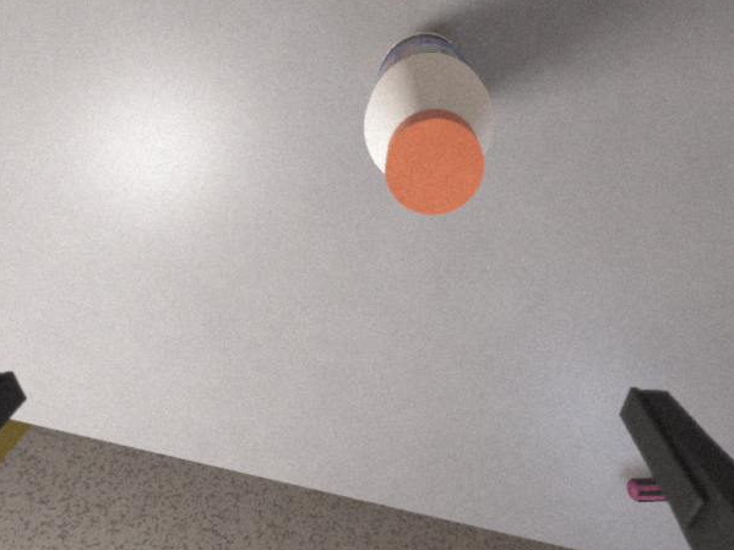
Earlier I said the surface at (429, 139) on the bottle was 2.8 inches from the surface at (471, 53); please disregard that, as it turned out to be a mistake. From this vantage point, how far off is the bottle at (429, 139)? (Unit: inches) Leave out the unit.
5.4
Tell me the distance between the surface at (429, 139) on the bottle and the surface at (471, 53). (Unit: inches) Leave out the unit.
6.4
